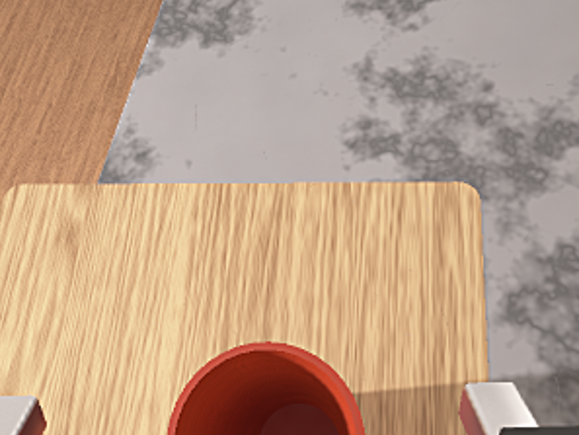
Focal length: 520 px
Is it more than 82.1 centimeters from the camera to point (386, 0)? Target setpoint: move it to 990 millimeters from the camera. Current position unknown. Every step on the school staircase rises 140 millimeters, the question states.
no

